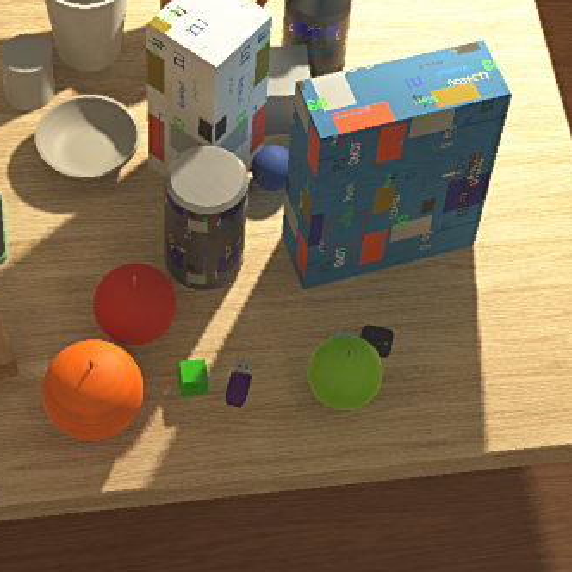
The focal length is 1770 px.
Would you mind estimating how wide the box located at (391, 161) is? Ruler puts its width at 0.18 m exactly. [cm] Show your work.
Physical size = 18.0 cm (your figure)
Answer: 18.0 cm
